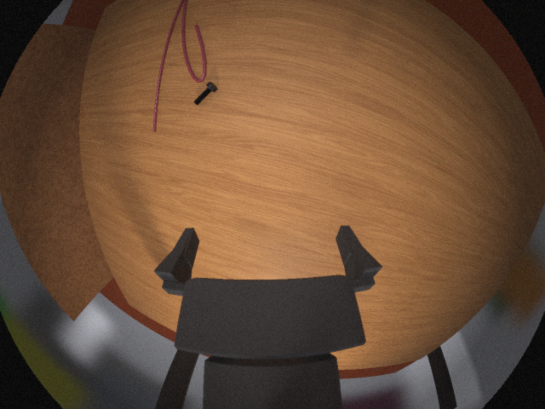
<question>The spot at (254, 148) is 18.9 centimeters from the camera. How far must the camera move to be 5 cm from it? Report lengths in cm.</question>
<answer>13.9</answer>
